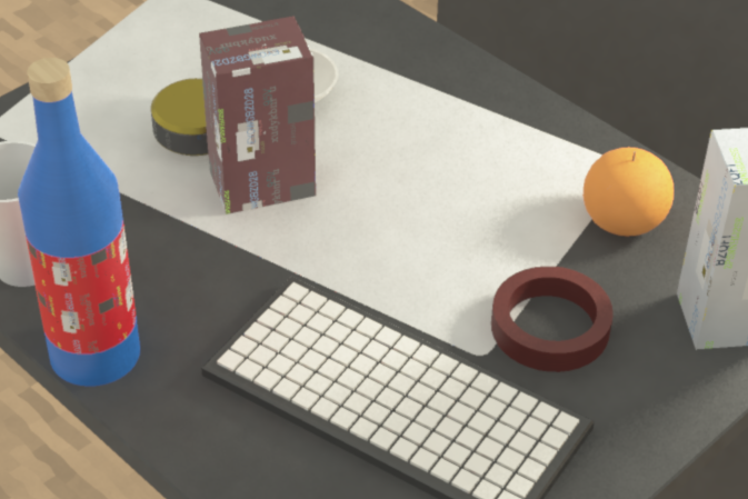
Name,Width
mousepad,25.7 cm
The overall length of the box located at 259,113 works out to 17.3 cm.
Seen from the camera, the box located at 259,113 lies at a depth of 139.1 cm.
